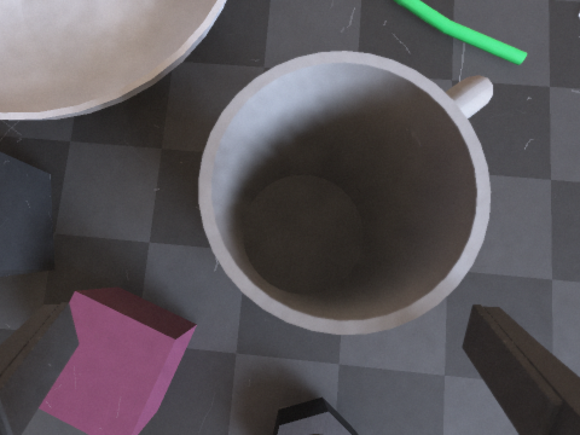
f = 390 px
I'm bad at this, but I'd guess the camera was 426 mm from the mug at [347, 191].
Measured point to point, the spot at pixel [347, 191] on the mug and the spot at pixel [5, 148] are 186 mm apart.
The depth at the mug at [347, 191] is 198 mm.
